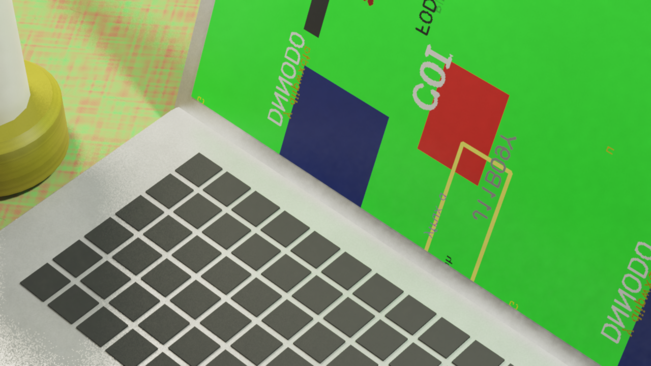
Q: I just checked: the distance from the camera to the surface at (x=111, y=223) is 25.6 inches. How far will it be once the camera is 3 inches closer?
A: That comes to 22.6 inches.
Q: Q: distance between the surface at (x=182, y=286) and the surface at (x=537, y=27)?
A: As the crow flies, the surface at (x=182, y=286) to the surface at (x=537, y=27) is 6.5 inches.
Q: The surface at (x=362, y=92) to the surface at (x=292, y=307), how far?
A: The distance from the surface at (x=362, y=92) to the surface at (x=292, y=307) is 3.3 inches.
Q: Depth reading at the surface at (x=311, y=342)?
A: In camera coordinates, the surface at (x=311, y=342) has a depth of 23.9 inches.
